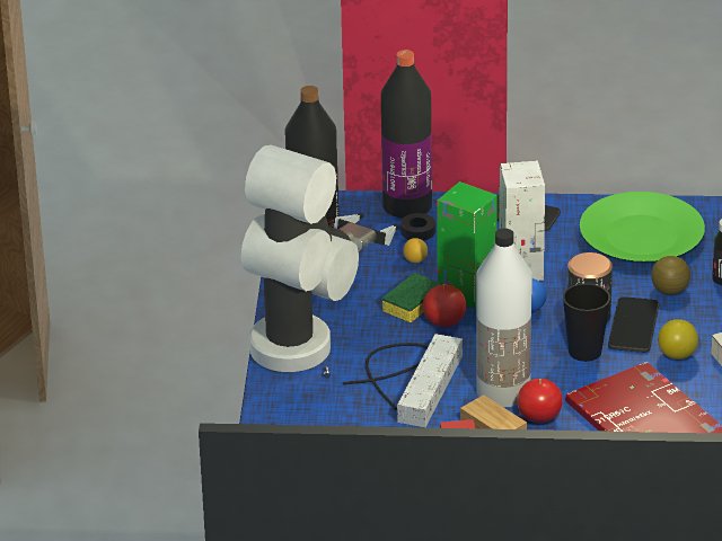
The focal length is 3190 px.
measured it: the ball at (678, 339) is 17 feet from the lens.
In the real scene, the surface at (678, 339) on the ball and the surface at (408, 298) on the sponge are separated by 1.5 feet, point to point.
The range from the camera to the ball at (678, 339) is 17 feet.
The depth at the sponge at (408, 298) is 17.5 feet.
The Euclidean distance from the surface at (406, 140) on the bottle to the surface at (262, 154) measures 1.5 feet.
